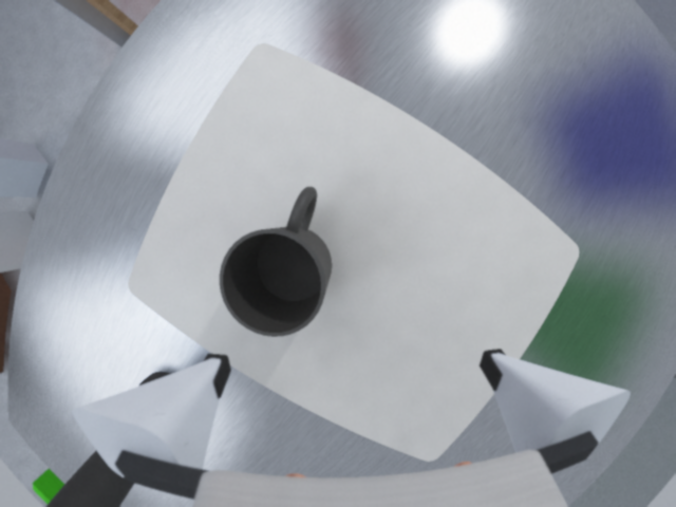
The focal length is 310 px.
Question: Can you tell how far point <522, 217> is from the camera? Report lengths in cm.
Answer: 29.1 centimetres.

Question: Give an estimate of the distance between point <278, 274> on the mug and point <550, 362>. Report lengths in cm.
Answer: 34.4 centimetres.

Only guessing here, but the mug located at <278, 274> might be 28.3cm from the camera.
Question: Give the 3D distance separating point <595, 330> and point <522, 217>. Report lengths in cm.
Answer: 19.9 centimetres.

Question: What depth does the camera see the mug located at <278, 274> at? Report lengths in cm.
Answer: 30.1 centimetres.

